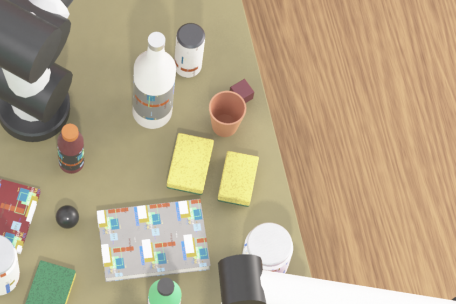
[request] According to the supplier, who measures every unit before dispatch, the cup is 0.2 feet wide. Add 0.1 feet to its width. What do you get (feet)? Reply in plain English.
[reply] Going by the figure you gave, it's 0.3 feet.
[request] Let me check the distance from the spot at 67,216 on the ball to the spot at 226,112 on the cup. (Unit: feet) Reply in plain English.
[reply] Straight-line distance, the spot at 67,216 on the ball to the spot at 226,112 on the cup: 1.1 feet.
